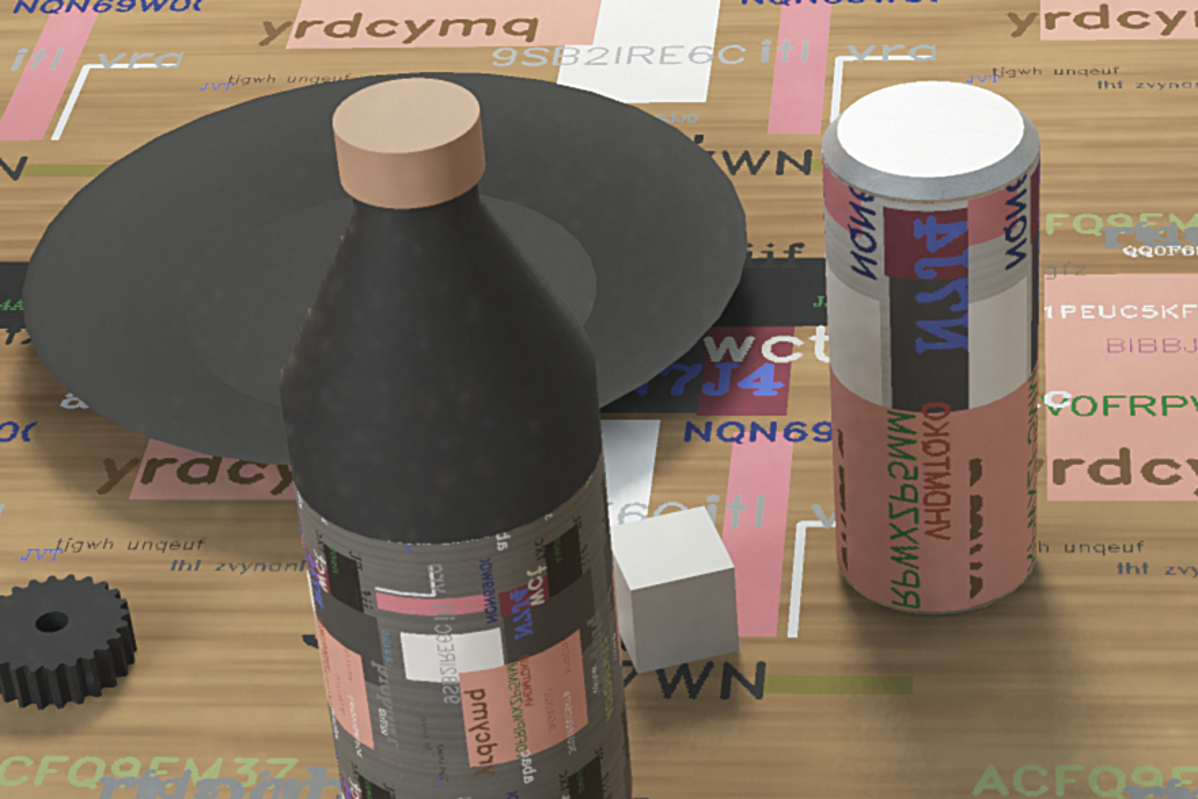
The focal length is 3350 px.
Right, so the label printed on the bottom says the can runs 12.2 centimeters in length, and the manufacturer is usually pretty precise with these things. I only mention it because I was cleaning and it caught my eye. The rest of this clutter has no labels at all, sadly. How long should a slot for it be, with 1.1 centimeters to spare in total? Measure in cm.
13.3 centimeters

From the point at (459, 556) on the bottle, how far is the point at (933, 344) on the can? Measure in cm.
roughly 14.3 centimeters

